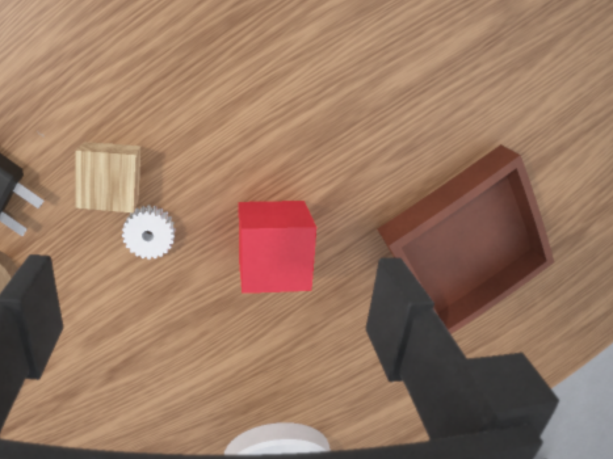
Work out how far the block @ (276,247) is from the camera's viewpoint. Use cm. 22.9
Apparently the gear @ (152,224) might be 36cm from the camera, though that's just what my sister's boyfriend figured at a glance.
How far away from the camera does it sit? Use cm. 24.1
